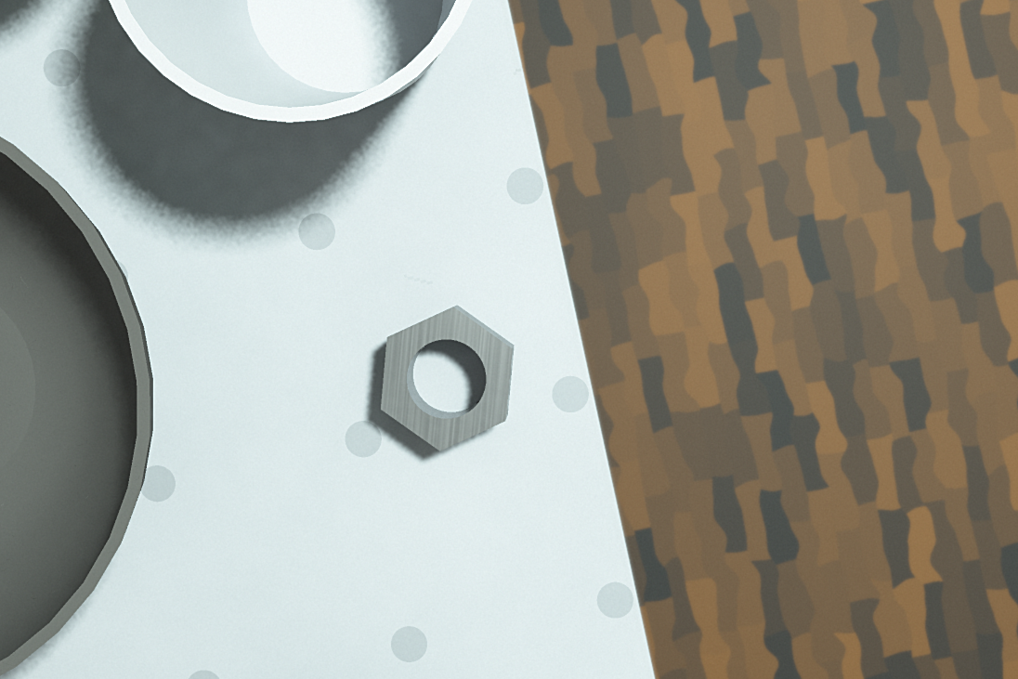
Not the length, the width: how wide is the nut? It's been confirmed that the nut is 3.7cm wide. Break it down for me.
True size ≈ 3.7 cm (as stated)
There's nothing to calculate: the width is 3.7 cm.
